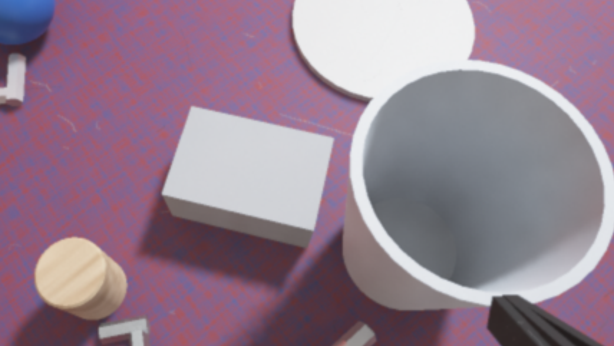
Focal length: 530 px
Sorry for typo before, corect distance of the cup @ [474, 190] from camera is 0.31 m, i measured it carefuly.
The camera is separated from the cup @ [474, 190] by 0.31 m.
